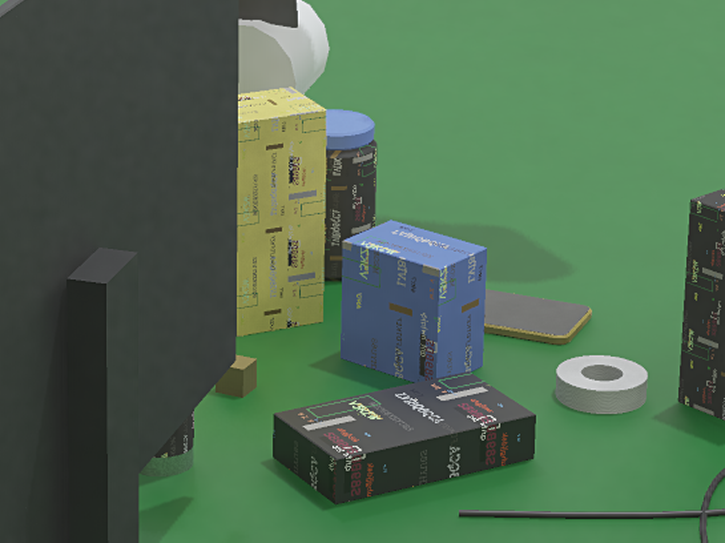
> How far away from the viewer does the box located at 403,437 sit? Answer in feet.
7.4 feet
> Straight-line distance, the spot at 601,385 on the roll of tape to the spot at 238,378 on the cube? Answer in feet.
0.9 feet
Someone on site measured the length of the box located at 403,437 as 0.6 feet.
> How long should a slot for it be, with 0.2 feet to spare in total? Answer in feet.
0.8 feet
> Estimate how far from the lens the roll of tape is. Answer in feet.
7.8 feet
